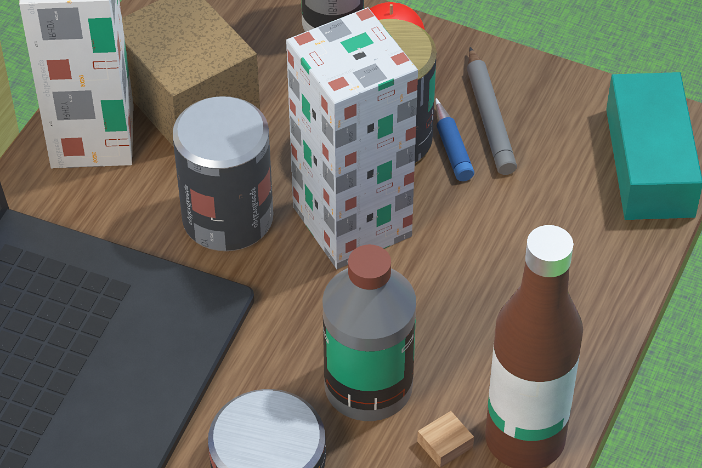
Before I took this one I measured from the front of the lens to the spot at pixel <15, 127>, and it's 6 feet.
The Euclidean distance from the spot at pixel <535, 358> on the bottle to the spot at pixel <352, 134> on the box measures 0.6 feet.
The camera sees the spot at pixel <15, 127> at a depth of 6 feet.
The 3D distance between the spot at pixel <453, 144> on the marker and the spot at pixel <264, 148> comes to 0.5 feet.
